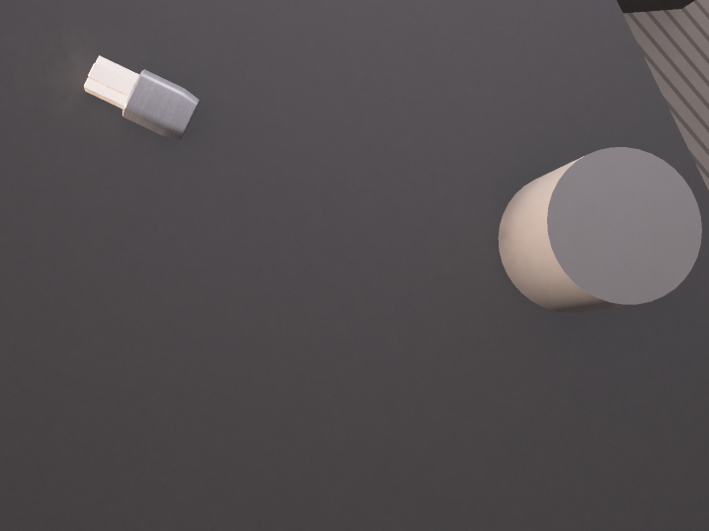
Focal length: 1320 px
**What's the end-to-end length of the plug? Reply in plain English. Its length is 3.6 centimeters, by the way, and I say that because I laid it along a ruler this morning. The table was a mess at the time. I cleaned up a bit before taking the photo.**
3.6 centimeters.

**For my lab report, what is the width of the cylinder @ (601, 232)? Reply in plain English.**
4.5 centimeters wide.

